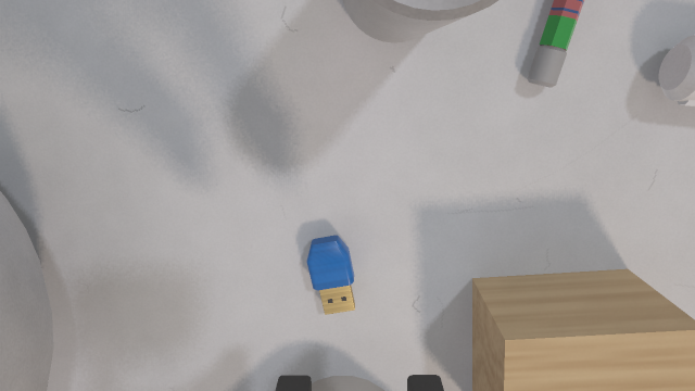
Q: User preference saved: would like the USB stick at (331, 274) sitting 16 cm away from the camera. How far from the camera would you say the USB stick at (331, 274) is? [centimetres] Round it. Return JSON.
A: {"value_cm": 17}
